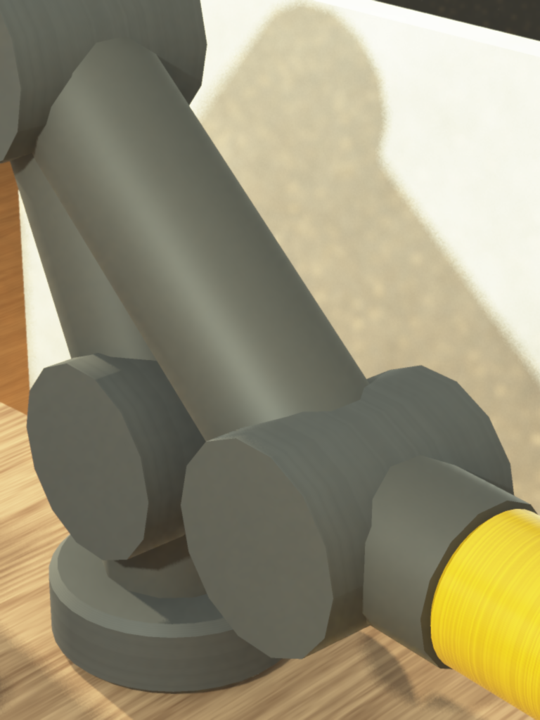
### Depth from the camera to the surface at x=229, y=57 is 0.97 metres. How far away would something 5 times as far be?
4.85 metres

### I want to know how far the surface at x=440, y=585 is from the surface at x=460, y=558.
0.011 metres

